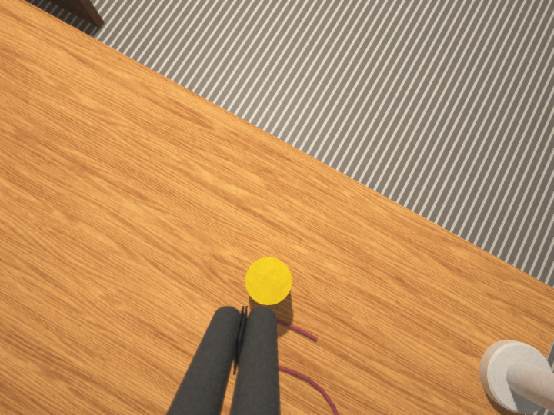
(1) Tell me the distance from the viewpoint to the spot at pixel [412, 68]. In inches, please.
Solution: about 49.1 inches
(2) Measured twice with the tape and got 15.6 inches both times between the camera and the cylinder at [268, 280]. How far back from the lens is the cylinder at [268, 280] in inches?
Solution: 15.6 inches
